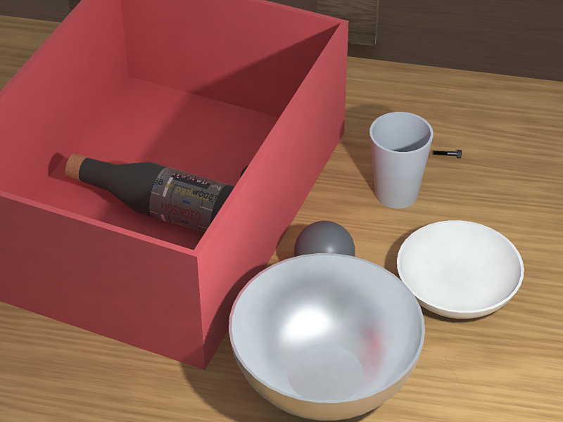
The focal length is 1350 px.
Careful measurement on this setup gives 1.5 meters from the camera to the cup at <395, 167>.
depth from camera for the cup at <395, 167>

1.5 meters

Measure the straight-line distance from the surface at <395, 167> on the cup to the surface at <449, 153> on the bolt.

approximately 0.14 meters

